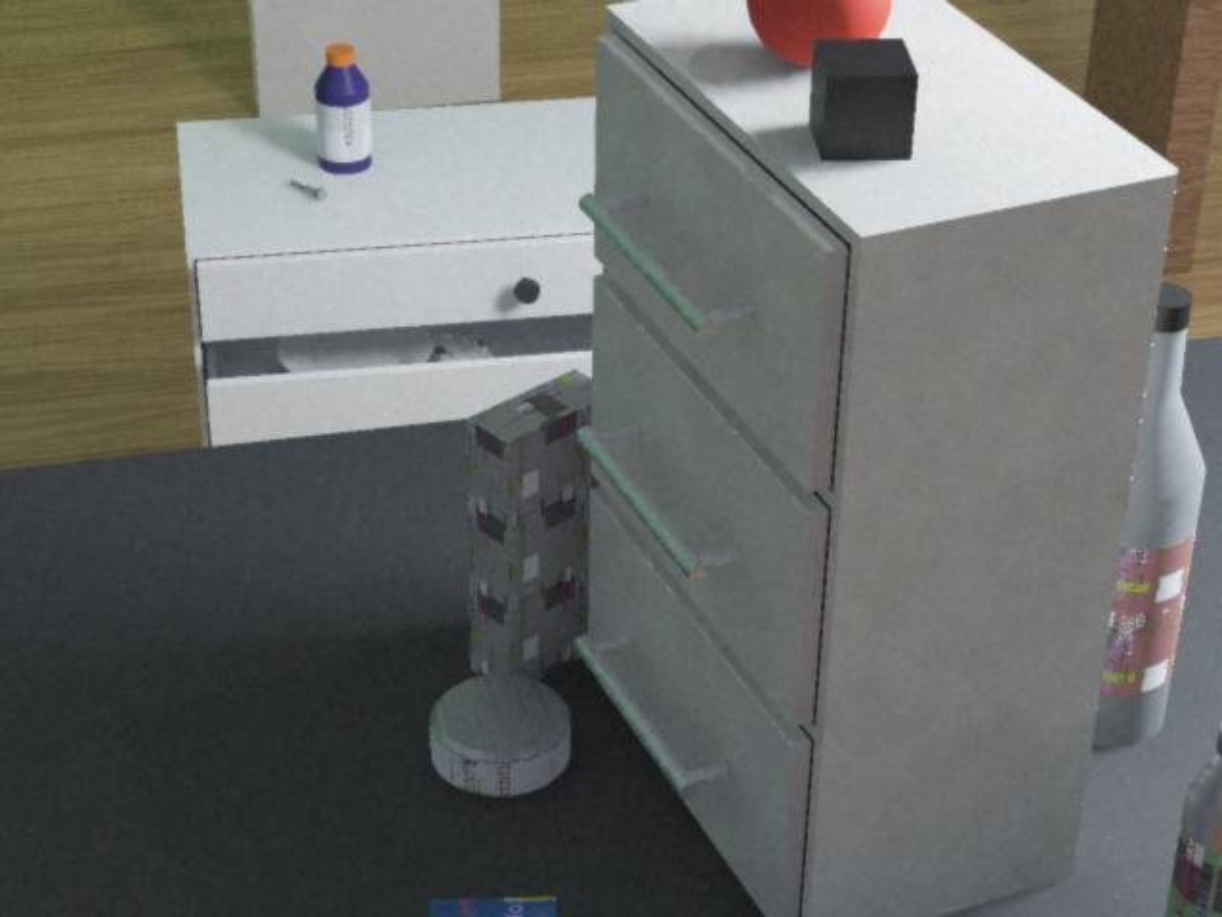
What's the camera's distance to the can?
1.54 meters

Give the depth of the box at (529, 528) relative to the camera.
1.57 meters

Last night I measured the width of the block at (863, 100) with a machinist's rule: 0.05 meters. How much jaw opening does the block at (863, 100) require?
0.05 meters

